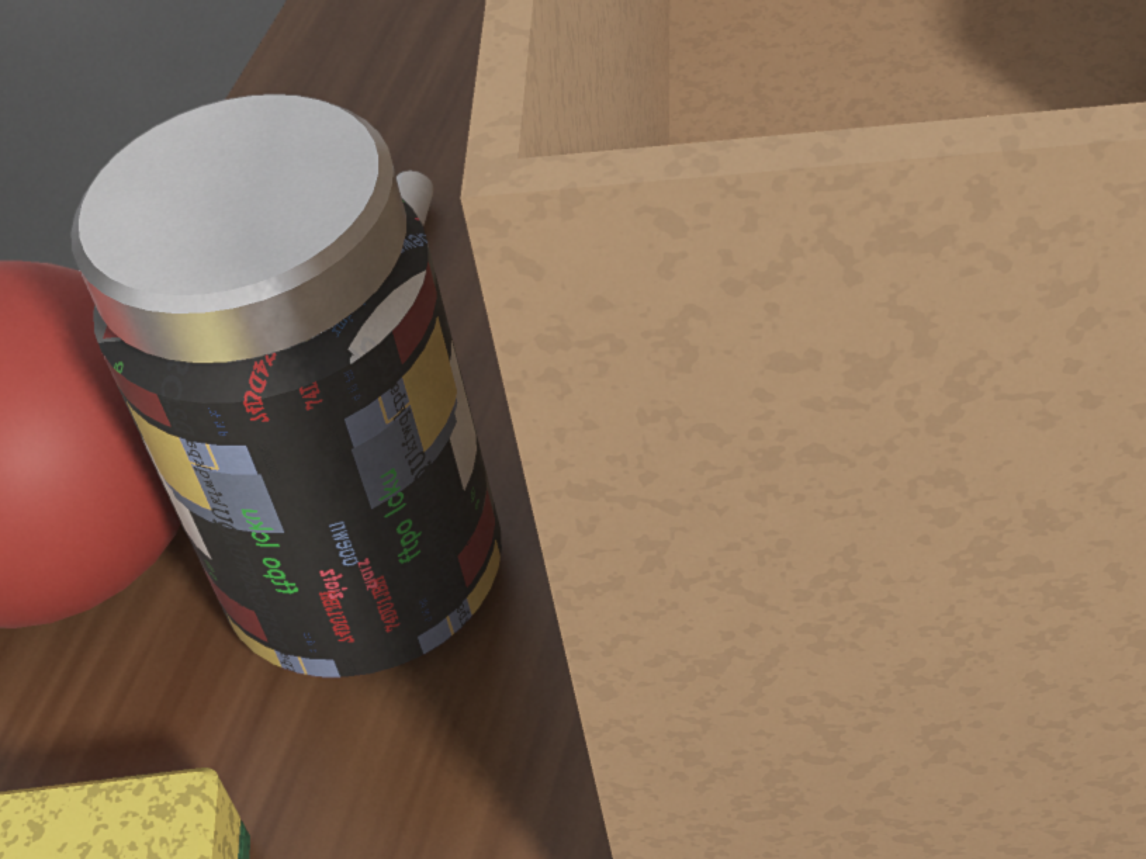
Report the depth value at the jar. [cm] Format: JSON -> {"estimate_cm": 27.4}
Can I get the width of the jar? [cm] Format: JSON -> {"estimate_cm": 5.8}
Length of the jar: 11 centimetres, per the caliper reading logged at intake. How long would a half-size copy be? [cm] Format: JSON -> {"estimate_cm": 5.5}
